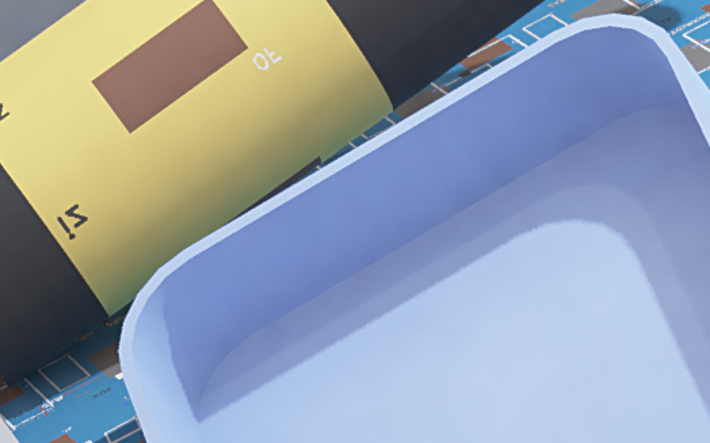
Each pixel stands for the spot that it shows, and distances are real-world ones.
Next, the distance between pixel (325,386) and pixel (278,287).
0.04 m.
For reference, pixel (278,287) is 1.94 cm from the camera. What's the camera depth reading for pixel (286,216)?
1.92 m.
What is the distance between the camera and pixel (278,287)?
1.94 cm can't be right. It looks like about 1.94 m.
